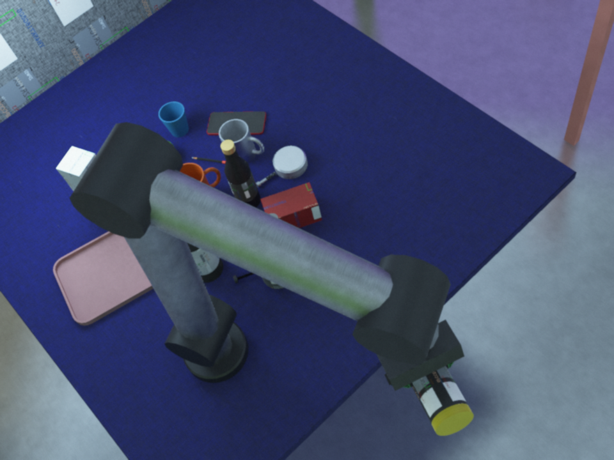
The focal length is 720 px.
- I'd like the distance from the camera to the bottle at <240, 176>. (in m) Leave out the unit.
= 1.677
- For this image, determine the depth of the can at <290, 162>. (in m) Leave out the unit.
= 1.812
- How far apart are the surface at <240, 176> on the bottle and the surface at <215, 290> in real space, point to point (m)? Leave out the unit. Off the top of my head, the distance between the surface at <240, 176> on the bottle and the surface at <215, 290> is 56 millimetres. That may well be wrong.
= 0.276
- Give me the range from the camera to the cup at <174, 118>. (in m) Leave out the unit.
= 1.957
